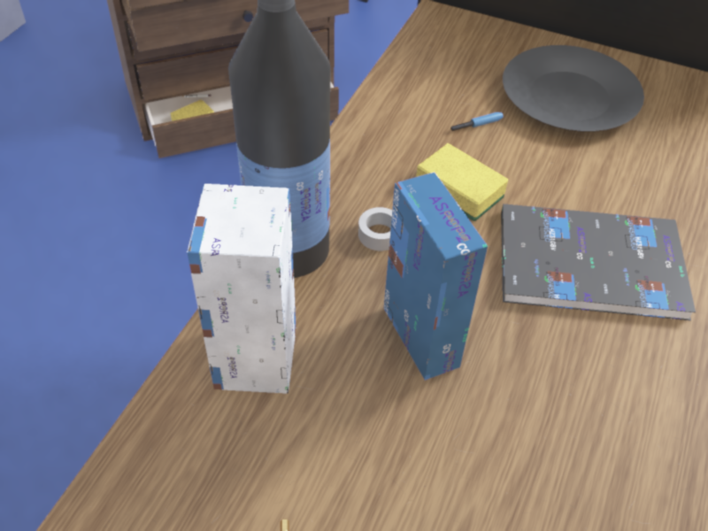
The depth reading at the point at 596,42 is 115 cm.
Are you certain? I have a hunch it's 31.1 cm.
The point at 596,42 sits 115 cm from the camera.
